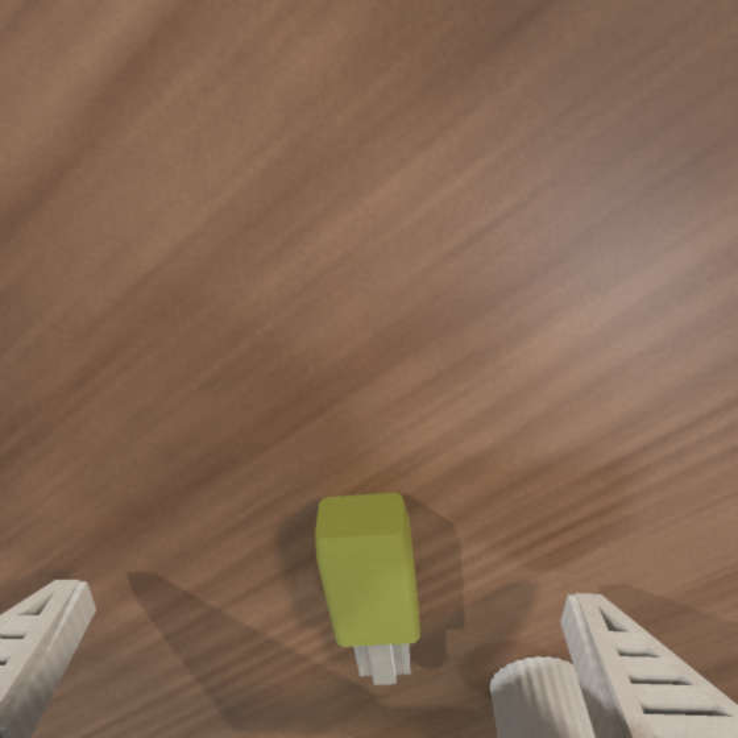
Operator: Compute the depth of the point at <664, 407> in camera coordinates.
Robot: About 10.3 centimeters
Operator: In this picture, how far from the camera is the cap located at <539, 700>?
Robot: About 13.4 centimeters
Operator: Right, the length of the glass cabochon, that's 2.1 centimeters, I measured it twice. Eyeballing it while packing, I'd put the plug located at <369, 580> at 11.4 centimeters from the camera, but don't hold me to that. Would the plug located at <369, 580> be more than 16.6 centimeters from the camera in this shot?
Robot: No
